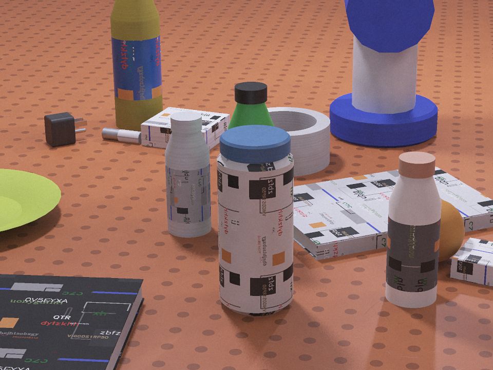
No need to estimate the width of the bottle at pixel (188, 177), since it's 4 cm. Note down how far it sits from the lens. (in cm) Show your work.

Physical span ~ 4.0 cm (given)
Edge pixels: (166, 175), (209, 173)
Apparent span = sqrt((209 - 166)**2 + (175 - 173)**2) = 43 px
Focal length ~ 1150 px
Depth = focal length * physical span / apparent span = 1150 * 4.0 / 43 = 107.0 cm
